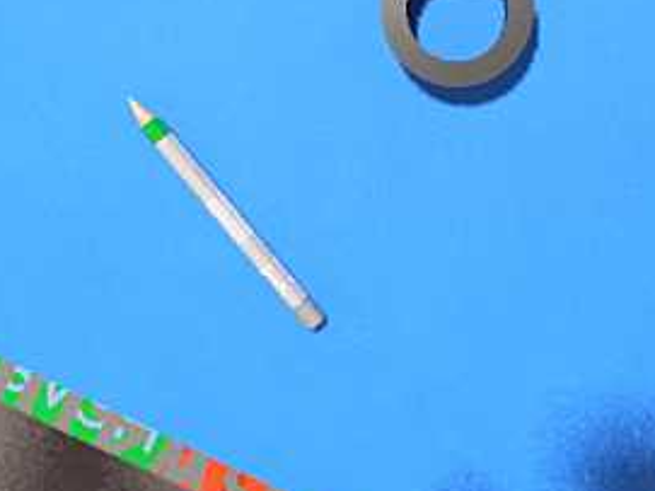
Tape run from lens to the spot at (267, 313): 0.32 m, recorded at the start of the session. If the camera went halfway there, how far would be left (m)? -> 0.16 m
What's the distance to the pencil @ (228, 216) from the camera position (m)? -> 0.308 m
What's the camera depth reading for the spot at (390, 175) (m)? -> 0.305 m
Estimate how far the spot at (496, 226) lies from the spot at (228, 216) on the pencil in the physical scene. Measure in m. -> 0.091 m
